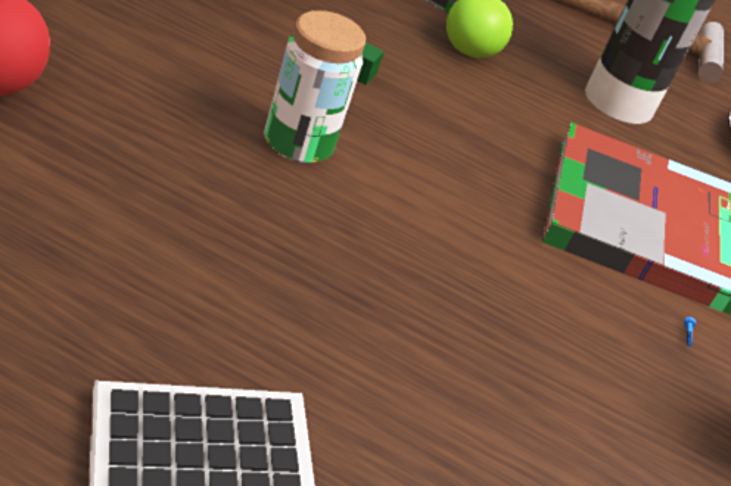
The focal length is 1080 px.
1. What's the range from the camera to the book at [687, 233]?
The camera is 37.2 inches from the book at [687, 233].
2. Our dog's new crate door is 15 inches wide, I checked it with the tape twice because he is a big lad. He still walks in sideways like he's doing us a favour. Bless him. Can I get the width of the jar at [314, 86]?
Looks like 2.3 inches.
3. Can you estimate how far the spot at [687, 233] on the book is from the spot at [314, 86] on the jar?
Just about 13.9 inches.
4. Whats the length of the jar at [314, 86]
Approximately 4.8 inches.
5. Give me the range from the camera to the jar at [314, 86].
The camera is 33.4 inches from the jar at [314, 86].
